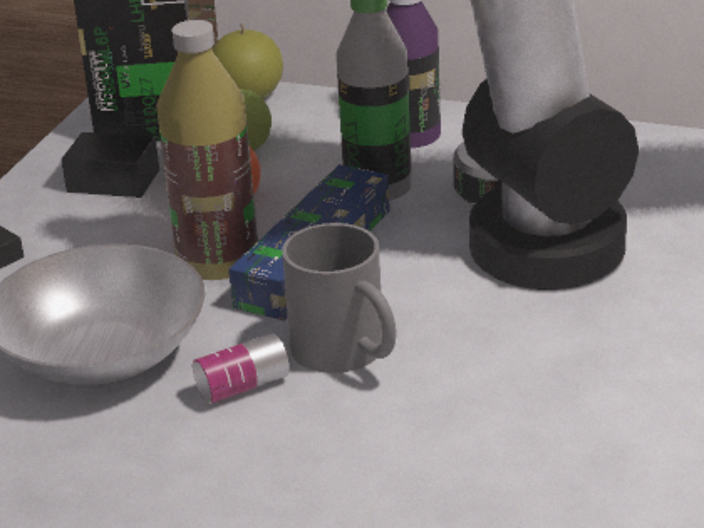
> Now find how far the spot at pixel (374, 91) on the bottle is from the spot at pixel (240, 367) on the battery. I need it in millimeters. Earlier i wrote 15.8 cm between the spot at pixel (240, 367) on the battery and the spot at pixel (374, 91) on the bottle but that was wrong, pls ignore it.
299mm
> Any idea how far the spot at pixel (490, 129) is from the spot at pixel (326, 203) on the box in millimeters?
155mm
